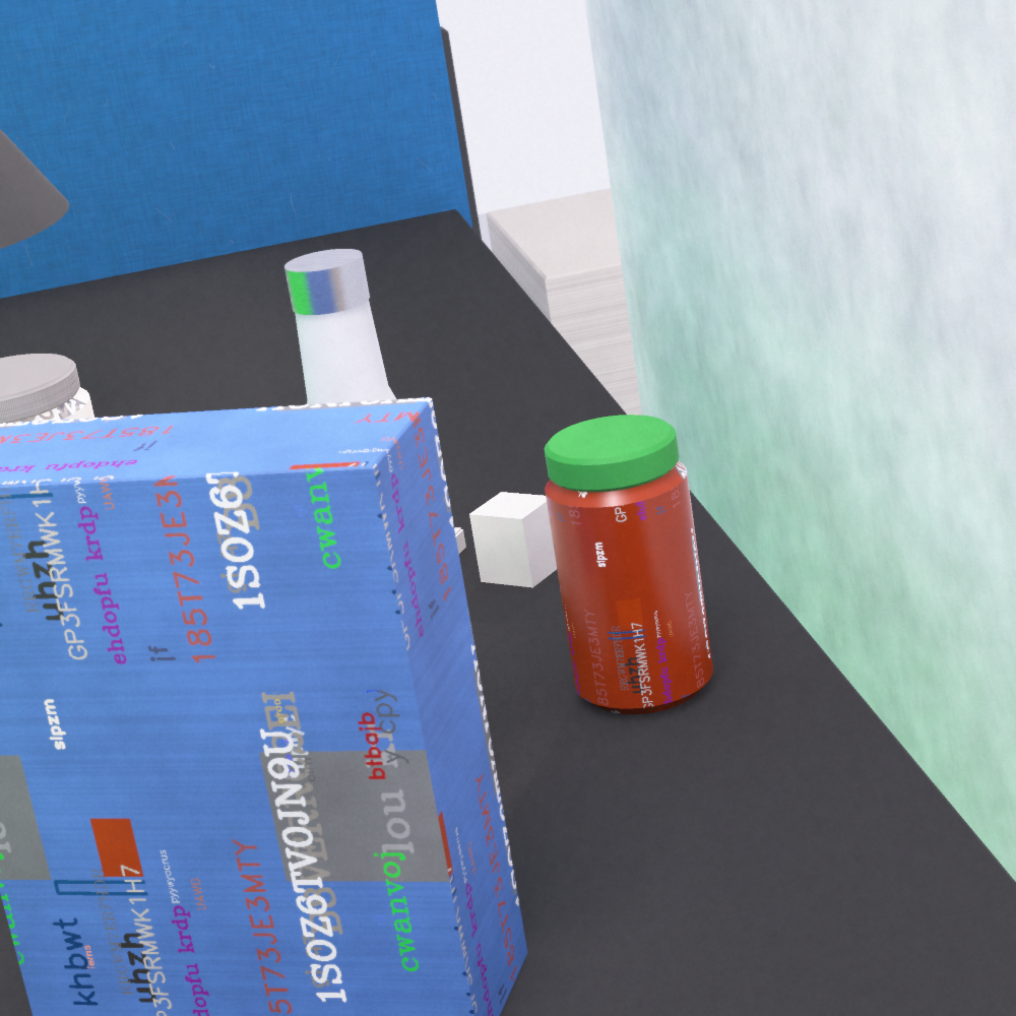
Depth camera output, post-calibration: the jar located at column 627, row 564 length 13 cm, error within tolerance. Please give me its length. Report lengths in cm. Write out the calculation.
Actual span ~ 13.0 cm (from the question)
Answer: 13.0 cm
